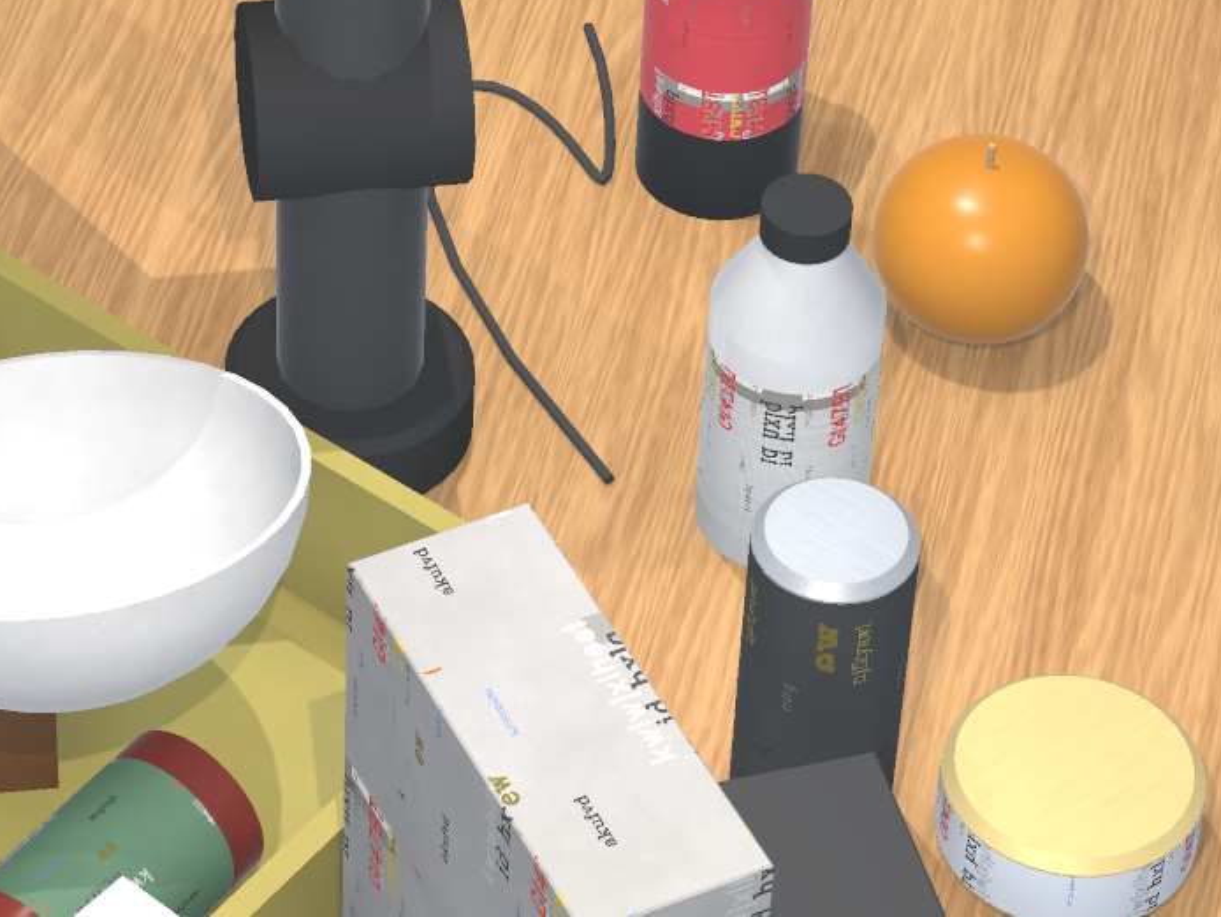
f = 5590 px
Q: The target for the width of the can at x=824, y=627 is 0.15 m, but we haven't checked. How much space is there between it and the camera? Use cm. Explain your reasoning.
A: Physical size ~ 5.1 cm
Endpoints: (743, 625), (908, 639)
Size in pixels = sqrt((908 - 743)**2 + (639 - 625)**2) = 166 px
Distance = focal length * physical size / size in pixels = 5590 * 5.1 / 166 = 171.7 cm
